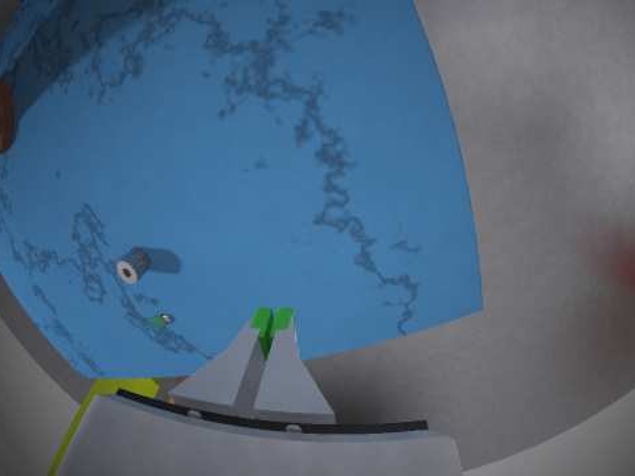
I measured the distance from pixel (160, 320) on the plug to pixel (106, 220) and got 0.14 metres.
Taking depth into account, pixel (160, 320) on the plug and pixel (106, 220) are 0.14 metres apart.
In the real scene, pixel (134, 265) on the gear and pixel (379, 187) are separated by 0.25 metres, point to point.
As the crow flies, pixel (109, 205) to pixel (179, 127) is 0.13 metres.
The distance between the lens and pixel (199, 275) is 0.28 metres.
